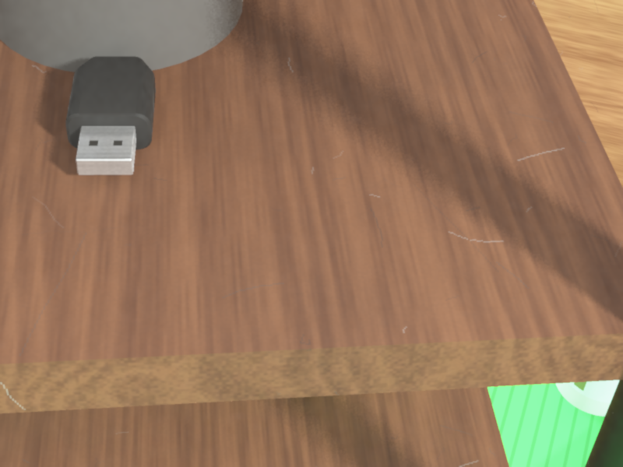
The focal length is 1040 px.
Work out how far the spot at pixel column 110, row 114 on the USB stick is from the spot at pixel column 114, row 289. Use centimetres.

4.5 cm

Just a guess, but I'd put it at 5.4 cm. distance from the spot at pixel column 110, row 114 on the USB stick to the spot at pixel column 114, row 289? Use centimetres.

4.5 cm

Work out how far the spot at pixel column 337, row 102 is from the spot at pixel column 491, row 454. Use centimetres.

14.4 cm

